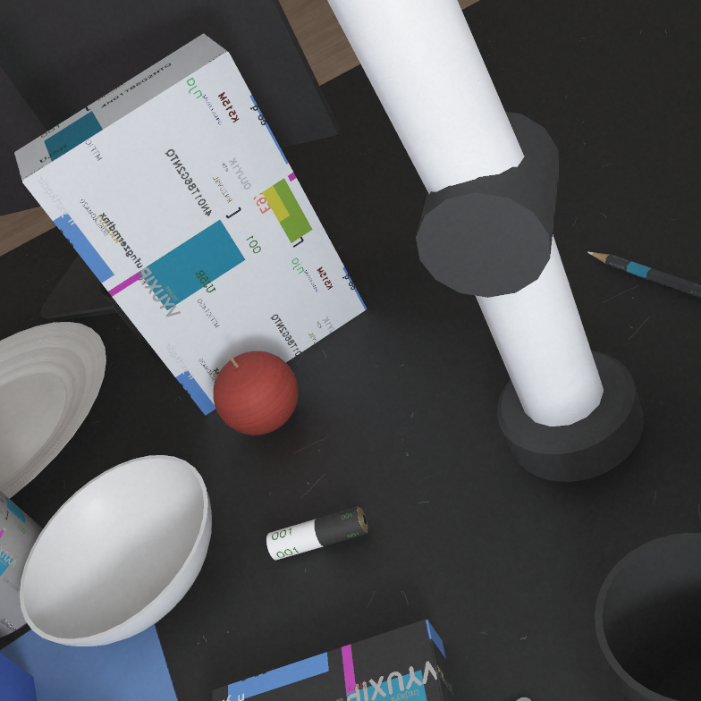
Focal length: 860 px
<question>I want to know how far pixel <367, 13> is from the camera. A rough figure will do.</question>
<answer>Approx. 14 inches</answer>
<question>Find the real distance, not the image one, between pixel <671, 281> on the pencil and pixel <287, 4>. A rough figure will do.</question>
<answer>Approx. 120 inches</answer>
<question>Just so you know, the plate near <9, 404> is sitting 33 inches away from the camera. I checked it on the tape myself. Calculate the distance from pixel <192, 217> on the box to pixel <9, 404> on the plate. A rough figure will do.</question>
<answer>Approx. 14 inches</answer>
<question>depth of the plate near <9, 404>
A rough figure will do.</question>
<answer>33 inches</answer>
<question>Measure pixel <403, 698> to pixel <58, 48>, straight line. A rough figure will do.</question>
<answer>Approx. 24 inches</answer>
